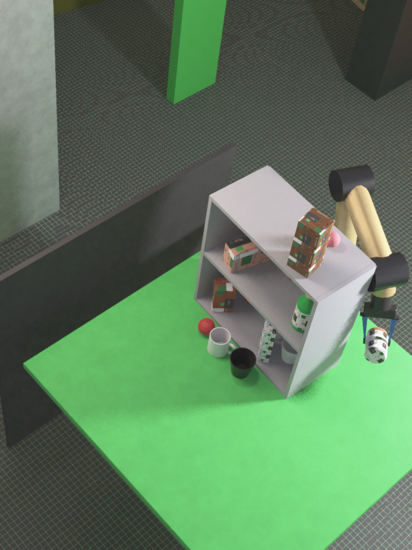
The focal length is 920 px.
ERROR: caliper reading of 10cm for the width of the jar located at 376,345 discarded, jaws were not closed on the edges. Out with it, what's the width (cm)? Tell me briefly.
The jar located at 376,345: about 7cm.
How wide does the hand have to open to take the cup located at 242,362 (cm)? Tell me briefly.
Just about 9cm.
